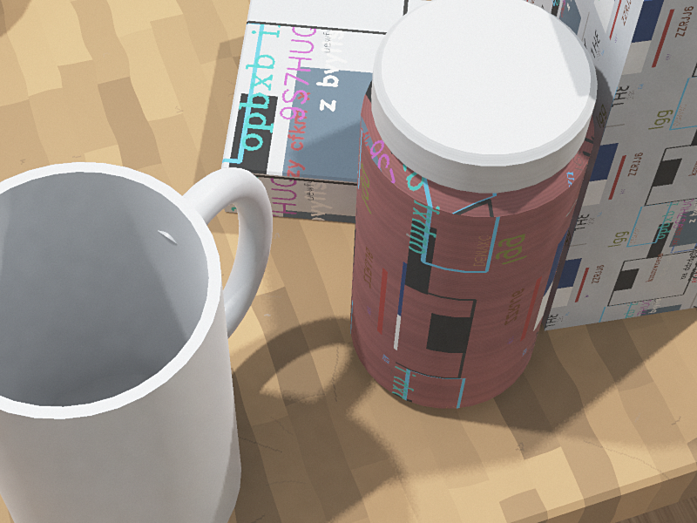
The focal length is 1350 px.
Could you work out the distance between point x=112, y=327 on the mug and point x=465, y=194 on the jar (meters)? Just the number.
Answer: 0.128
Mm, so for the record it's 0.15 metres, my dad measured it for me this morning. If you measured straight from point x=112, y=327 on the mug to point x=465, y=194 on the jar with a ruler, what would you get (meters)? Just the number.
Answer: 0.15
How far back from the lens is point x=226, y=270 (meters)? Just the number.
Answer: 0.536
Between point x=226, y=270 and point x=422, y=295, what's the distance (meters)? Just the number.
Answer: 0.124
